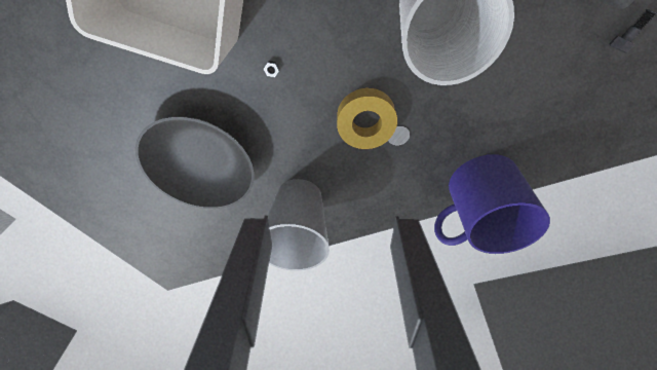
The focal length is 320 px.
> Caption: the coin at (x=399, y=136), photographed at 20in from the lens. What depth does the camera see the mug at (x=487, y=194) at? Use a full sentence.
The distance between the lens and the mug at (x=487, y=194) is 18.7in.
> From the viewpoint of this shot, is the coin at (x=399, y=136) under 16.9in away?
no
